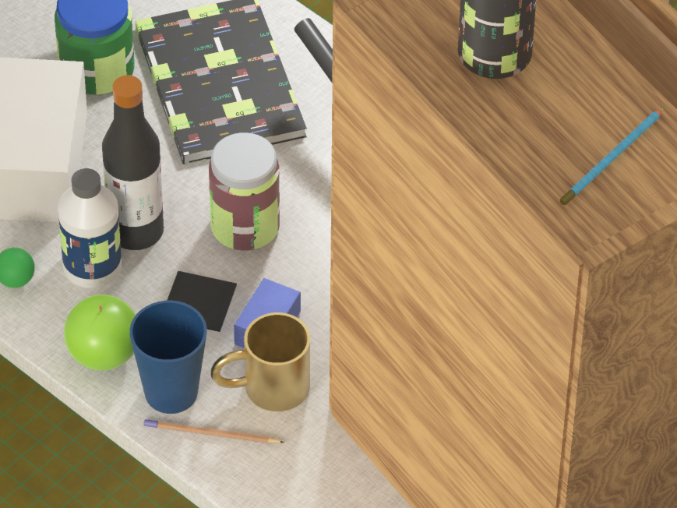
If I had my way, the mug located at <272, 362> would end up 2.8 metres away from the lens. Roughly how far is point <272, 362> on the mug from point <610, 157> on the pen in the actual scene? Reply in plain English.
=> 0.65 metres or so.
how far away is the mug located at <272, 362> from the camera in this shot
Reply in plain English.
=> Looks like 3.61 metres.
